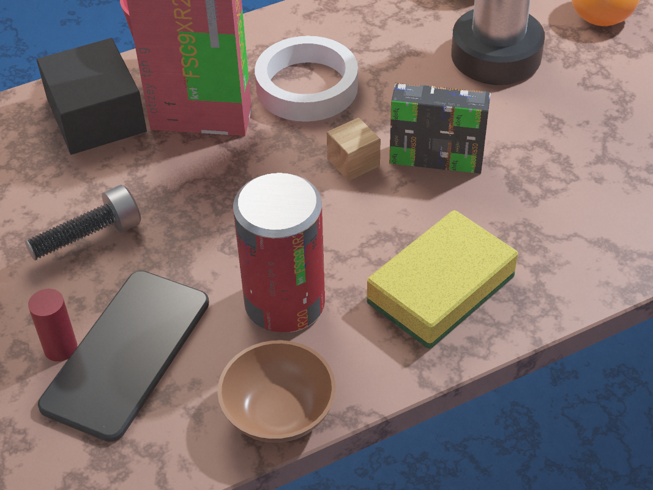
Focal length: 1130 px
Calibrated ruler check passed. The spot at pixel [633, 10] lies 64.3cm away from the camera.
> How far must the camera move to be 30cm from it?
34.3cm
